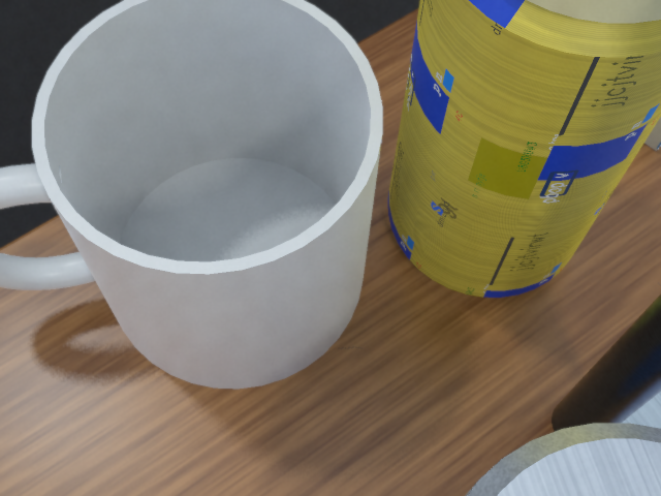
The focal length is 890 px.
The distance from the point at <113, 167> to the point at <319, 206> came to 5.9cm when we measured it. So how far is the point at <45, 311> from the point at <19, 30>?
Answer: 31.9cm
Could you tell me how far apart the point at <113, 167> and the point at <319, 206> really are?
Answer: 5.9cm
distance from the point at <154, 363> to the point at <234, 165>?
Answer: 6.2cm
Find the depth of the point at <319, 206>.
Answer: 25.2cm
